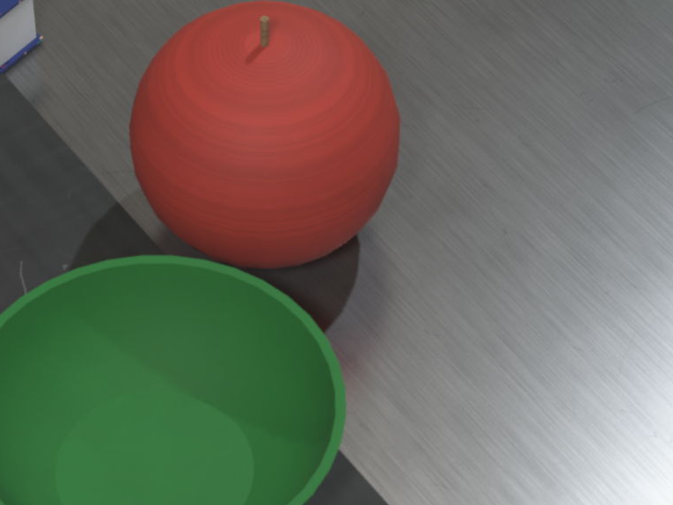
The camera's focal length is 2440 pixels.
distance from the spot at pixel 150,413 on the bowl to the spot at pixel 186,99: 9 cm.
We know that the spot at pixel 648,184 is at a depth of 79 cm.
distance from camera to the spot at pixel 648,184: 79 cm.
